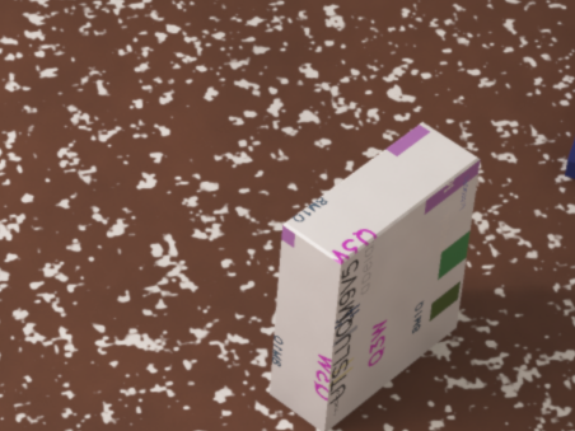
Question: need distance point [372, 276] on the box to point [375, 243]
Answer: approximately 0.6 inches

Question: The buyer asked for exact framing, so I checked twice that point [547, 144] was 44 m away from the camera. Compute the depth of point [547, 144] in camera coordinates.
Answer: Roughly 44 inches. The 44 m figure must have the wrong number or unit.

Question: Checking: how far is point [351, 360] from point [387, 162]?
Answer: approximately 2.7 inches

